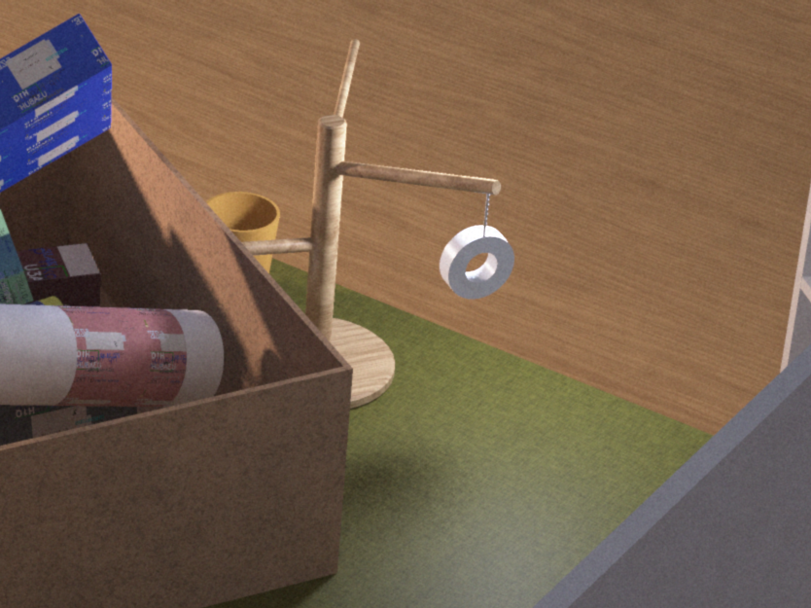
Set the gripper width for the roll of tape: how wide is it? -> It's about 7 cm across.
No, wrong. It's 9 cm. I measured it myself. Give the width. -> I'll go with the given 9 cm.
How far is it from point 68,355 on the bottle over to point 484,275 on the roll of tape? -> 58 cm
